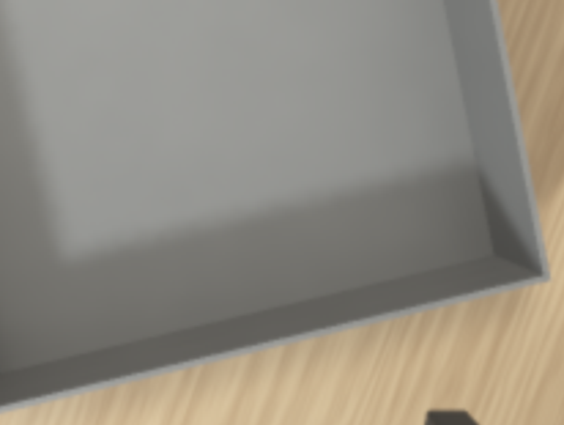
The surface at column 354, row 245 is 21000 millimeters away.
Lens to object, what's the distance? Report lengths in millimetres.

I think there's been a mix-up: it looks like 454 millimeters, not 21000 millimeters.

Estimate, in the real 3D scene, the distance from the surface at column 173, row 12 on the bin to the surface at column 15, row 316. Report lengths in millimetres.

174 millimeters.

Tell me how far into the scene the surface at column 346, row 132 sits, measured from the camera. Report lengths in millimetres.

447 millimeters.

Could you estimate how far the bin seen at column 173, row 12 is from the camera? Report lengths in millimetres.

427 millimeters.

